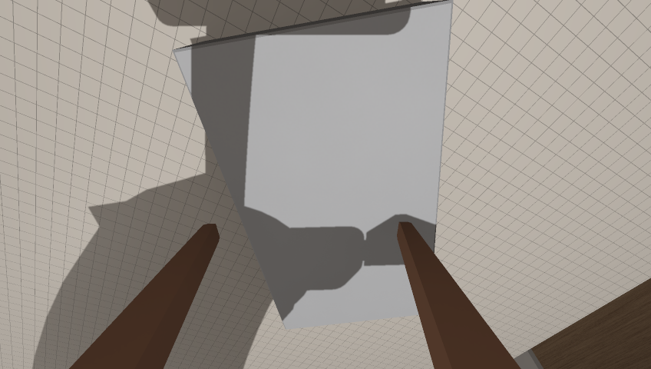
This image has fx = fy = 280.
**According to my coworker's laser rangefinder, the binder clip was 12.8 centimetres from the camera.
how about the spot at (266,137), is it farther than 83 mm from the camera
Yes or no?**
Yes.

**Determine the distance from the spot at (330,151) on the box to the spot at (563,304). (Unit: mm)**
About 234 mm.

